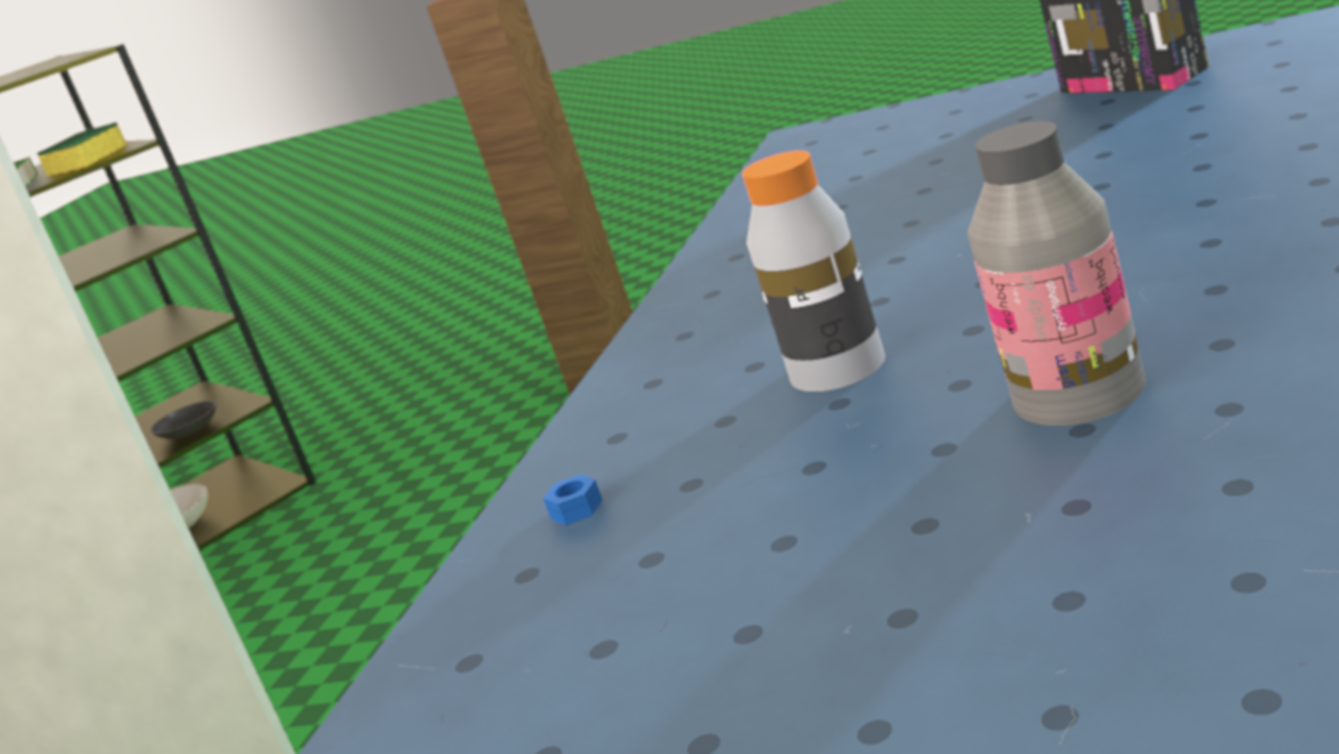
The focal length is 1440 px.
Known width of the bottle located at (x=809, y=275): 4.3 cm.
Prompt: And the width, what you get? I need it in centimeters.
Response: 4.3 cm

